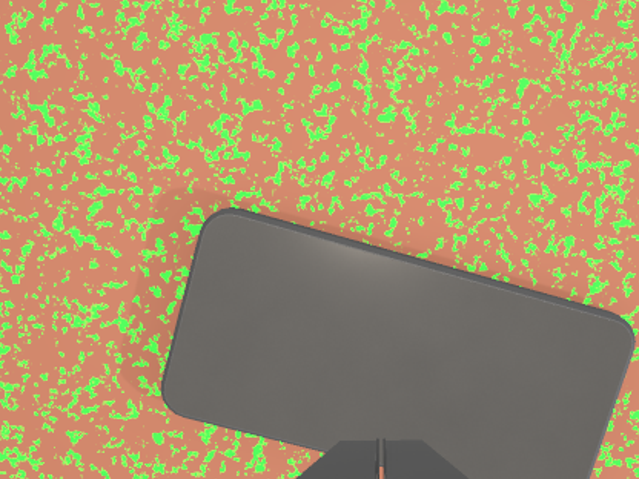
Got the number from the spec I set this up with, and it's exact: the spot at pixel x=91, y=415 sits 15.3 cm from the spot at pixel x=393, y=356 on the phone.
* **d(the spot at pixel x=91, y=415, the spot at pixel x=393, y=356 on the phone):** 15.3 cm
